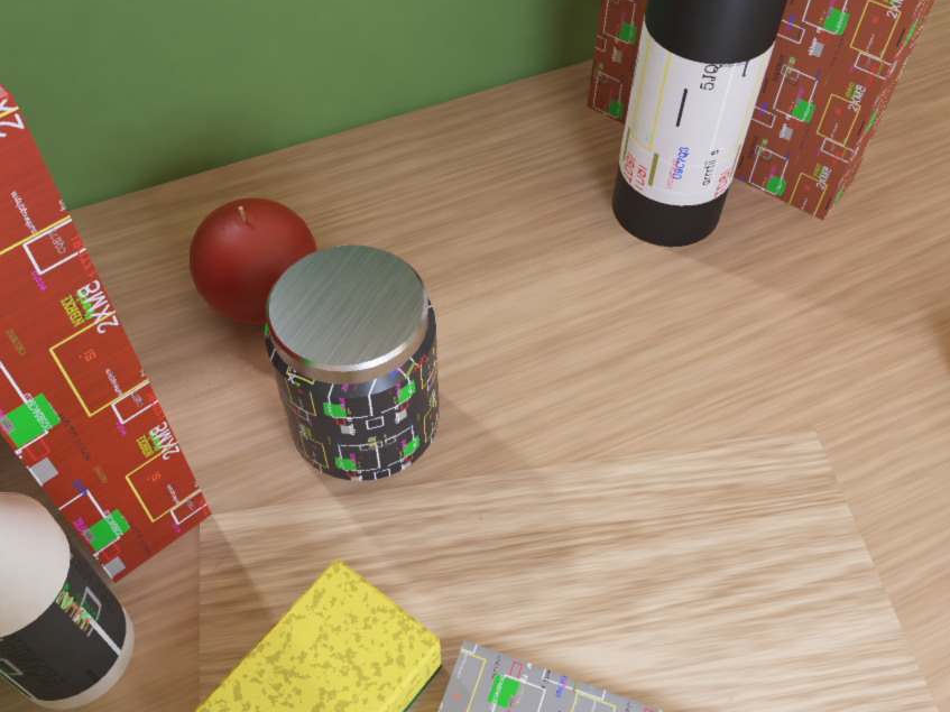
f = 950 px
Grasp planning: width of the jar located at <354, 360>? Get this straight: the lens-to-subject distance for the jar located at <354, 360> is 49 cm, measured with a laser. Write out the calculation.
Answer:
Depth = 49.0 cm (from the question)
Edge pixels: (272, 366), (436, 358)
Span in the image = √((436 - 272)² + (366 - 358)²) = 164 px
Physical span = depth · span in the image / focal length = 49.0 · 164 / 950 = 8.5 cm
